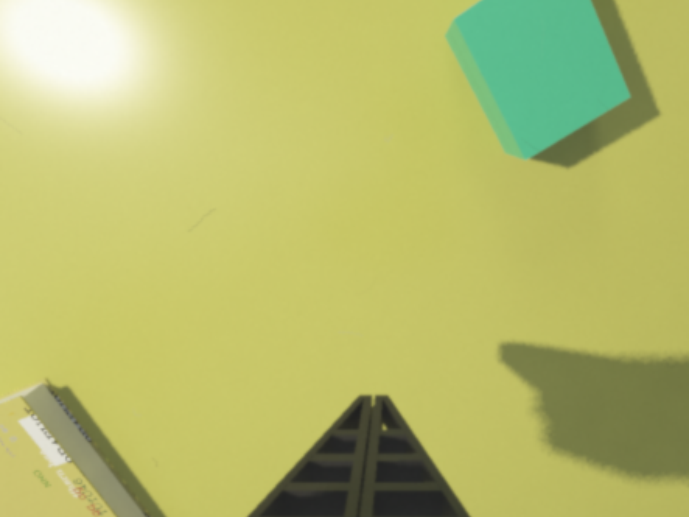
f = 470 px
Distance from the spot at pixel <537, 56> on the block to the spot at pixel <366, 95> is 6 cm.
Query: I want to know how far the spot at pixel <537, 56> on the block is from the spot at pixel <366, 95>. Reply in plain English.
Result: Measured in 3D, the distance from the spot at pixel <537, 56> on the block to the spot at pixel <366, 95> is 6 cm.
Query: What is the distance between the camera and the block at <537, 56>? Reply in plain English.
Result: The depth of the block at <537, 56> is 13.3 cm.
